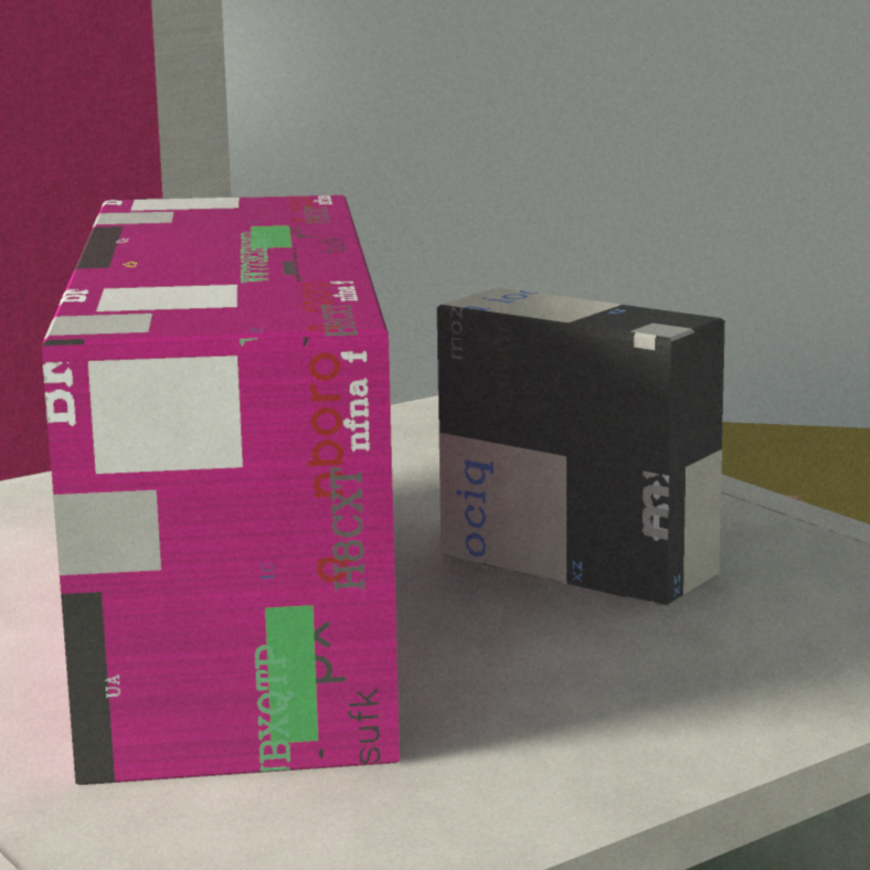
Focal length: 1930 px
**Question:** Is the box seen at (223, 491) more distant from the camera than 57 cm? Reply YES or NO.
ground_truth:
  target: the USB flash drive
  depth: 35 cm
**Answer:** NO

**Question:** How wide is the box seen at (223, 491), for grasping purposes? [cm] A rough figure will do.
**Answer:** 7

